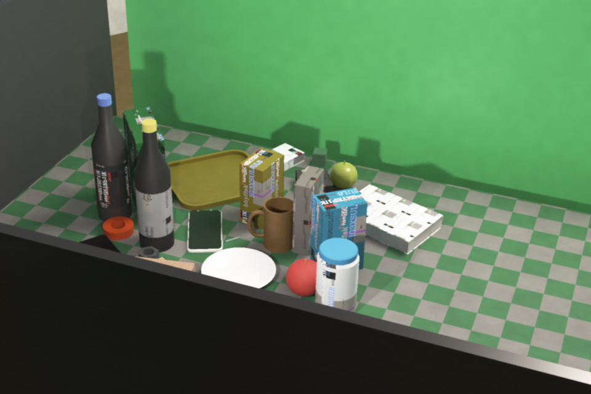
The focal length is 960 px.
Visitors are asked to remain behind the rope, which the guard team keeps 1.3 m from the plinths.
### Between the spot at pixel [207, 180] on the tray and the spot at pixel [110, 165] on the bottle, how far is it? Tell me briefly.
The distance is about 0.3 m.

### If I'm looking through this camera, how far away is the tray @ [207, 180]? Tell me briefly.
The camera is 2.3 m from the tray @ [207, 180].

